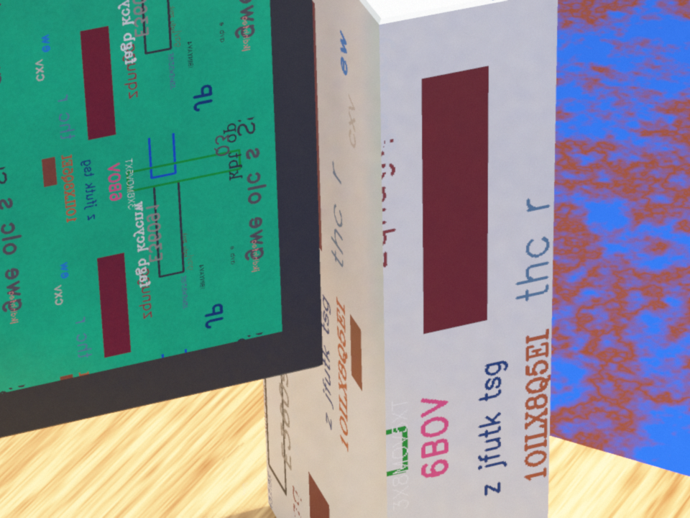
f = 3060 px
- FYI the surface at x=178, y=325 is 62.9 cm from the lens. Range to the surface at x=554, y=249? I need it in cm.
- 256 cm
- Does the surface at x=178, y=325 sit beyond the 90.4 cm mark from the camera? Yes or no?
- No
